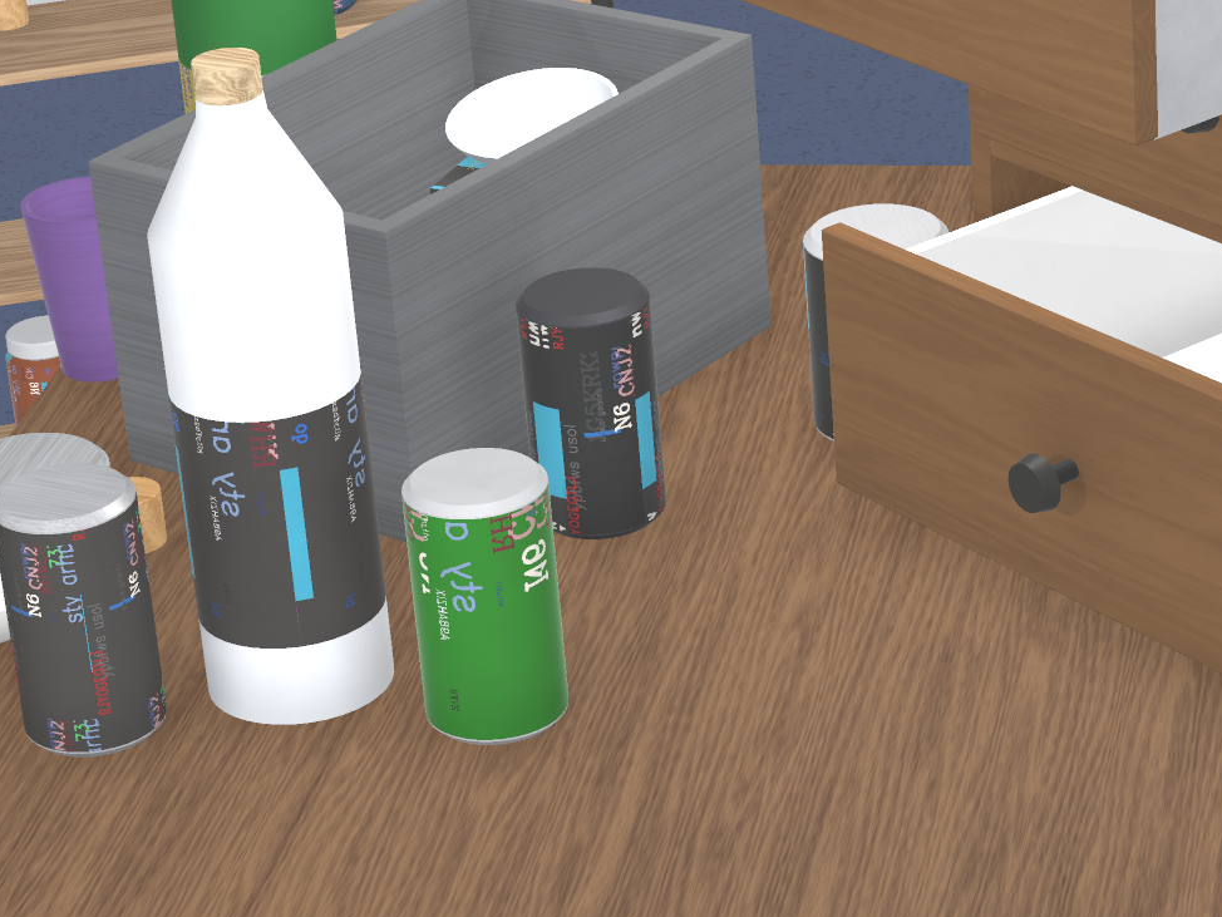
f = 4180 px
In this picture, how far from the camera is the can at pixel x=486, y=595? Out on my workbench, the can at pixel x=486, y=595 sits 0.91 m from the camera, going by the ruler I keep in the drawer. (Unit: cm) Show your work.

Distance from the camera = 91.0 cm (as stated)
Answer: 91.0 cm
